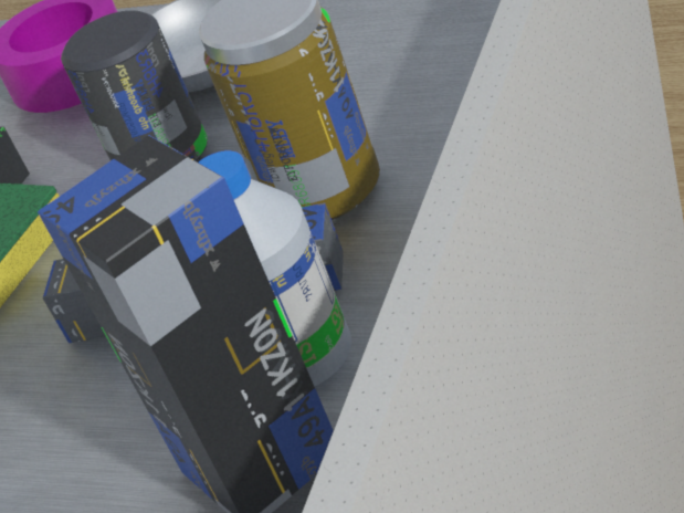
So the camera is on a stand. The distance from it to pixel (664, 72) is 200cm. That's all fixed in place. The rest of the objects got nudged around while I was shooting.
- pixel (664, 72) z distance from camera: 200cm
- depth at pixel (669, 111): 192.6cm
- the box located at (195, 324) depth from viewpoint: 51.6cm
